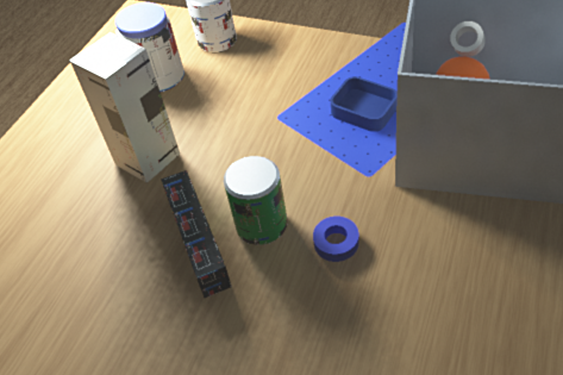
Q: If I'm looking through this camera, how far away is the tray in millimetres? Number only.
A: 1102
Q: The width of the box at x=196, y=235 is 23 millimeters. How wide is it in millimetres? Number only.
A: 23
